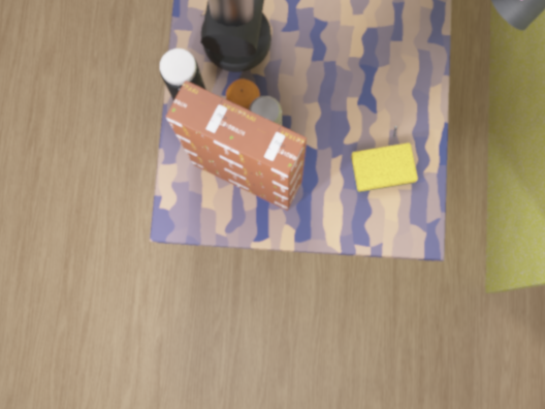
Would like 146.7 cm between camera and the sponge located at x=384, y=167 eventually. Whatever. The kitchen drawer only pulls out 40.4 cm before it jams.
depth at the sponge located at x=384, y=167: 126.4 cm
